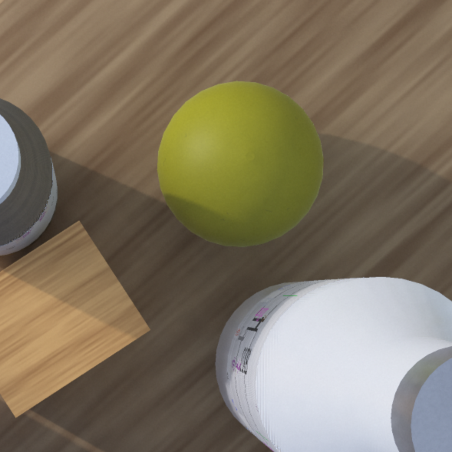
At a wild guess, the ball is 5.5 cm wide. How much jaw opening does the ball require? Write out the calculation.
Depth ≈ 45.1 cm
Edge pixels: (157, 164), (323, 164)
Size in pixels = 323 − 157 = 166 px
Focal length ≈ 1340 px
Real size = depth × size in pixels / focal length = 45.1 × 166 / 1340 = 5.6 cm
